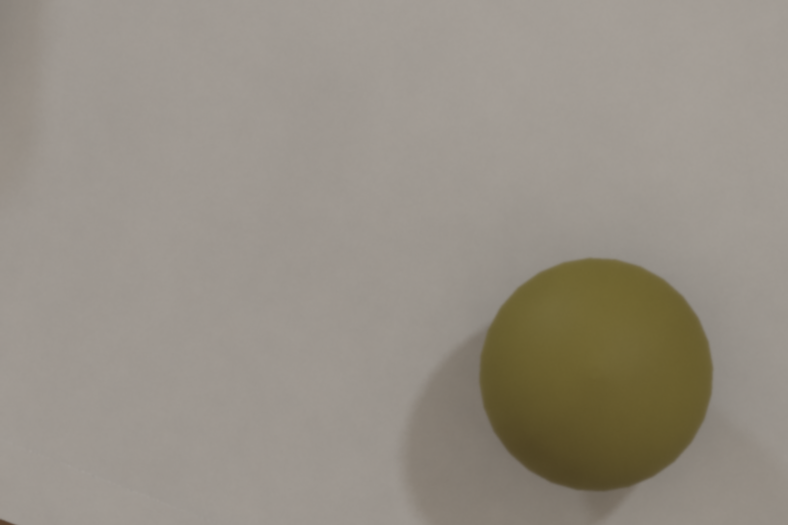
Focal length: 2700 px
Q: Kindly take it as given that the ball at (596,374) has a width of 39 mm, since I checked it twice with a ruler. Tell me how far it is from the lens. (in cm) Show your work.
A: Actual size ≈ 3.9 cm (given)
Edge pixels: (479, 374), (712, 374)
Size in pixels = 712 − 479 = 233 px
Distance from the camera = focal length × actual size ÷ size in pixels = 2700 × 3.9 ÷ 233 = 45.2 cm
